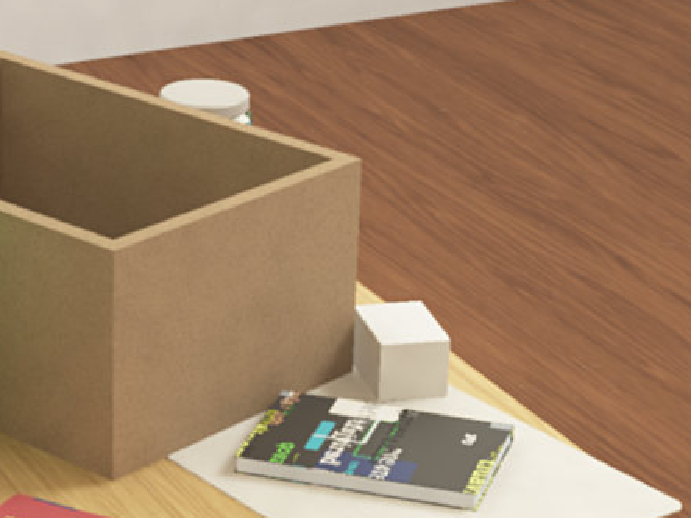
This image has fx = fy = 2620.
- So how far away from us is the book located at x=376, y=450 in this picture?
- about 1.83 metres
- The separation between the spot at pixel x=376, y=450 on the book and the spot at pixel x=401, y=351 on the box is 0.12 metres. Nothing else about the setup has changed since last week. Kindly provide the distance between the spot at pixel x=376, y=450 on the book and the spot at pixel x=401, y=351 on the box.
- 0.12 metres
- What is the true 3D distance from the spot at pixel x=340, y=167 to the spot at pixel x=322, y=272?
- about 0.08 metres
